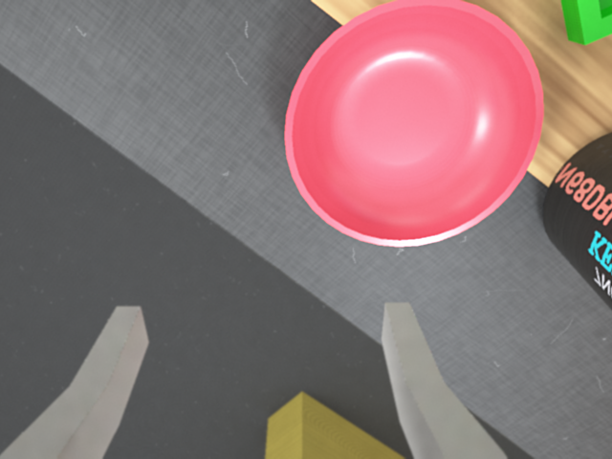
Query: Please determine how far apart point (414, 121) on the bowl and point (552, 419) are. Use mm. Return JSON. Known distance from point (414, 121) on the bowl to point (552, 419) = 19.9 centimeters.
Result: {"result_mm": 199}
